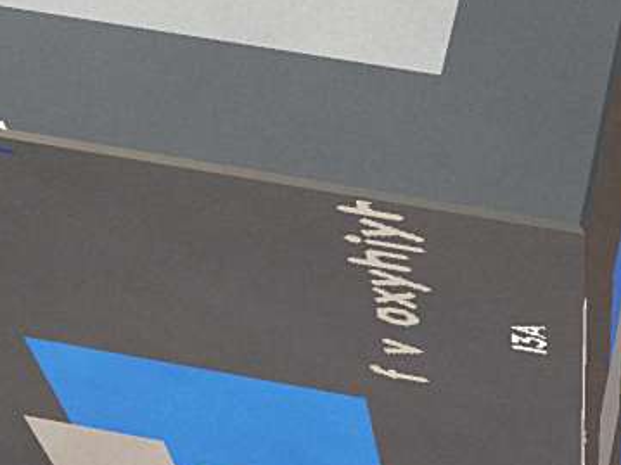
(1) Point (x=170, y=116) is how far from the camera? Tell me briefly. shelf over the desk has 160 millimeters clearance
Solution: The camera is 270 millimeters from point (x=170, y=116).
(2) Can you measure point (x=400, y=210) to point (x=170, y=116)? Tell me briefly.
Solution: Around 30 millimeters, point to point.
